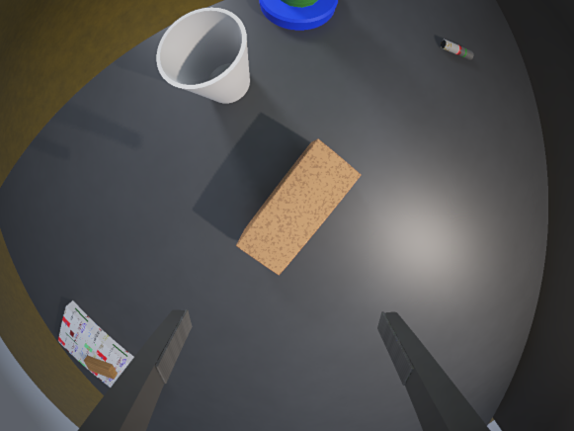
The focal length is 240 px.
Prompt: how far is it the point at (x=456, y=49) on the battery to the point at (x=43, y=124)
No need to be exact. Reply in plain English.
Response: I'd say 174 cm.

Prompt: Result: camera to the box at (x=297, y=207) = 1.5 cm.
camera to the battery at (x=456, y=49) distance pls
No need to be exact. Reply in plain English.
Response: The depth is 21 cm.

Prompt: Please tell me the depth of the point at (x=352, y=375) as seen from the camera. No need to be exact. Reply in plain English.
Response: It's 33 cm away.

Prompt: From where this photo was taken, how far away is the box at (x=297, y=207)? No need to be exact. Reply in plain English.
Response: About 21 cm, going by the photo. Is 1.5 cm a typo?

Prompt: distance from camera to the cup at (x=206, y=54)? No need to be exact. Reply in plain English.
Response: Maybe 19 cm.

